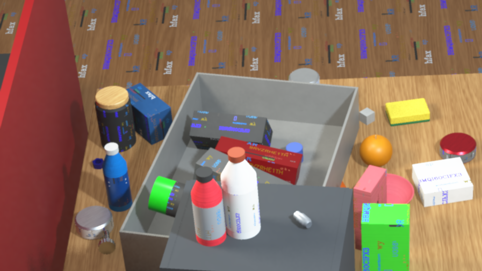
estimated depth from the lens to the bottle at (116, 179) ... 10.5 feet
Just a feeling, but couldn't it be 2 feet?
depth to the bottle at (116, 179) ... 10.5 feet
